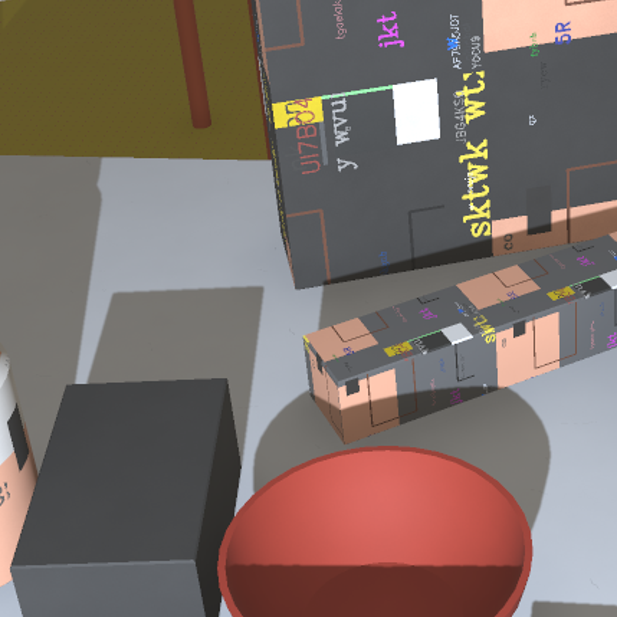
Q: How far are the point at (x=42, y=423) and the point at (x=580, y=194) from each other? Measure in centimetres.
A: 29.9
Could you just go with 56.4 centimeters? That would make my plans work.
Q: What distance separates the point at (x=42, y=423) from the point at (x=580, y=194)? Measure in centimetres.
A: 29.9
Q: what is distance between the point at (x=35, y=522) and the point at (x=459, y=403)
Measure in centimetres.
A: 21.4
